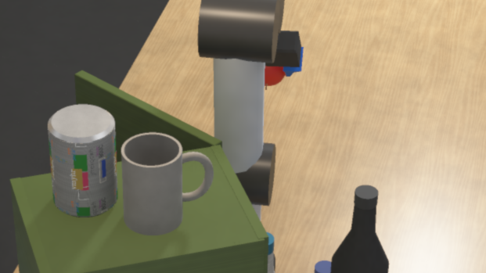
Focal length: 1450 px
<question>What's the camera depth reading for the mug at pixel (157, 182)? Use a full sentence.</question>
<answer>The camera is separated from the mug at pixel (157, 182) by 1.58 m.</answer>
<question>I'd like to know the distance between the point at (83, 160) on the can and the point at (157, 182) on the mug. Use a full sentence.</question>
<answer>From the point at (83, 160) on the can to the point at (157, 182) on the mug it is 0.09 m.</answer>
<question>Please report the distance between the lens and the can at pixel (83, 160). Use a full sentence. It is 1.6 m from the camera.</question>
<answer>The can at pixel (83, 160) has a depth from the camera of 1.6 m.</answer>
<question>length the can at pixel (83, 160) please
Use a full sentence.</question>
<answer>The overall length of the can at pixel (83, 160) works out to 0.13 m.</answer>
